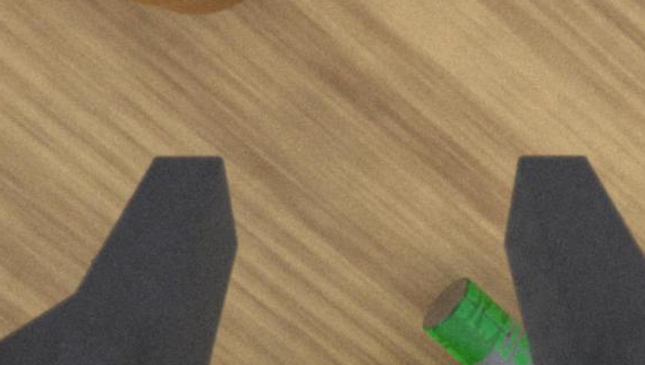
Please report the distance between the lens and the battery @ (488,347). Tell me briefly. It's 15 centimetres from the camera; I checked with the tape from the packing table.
According to the information above, 15 centimetres.
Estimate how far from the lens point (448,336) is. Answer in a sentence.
The camera is 15.1 centimetres from point (448,336).
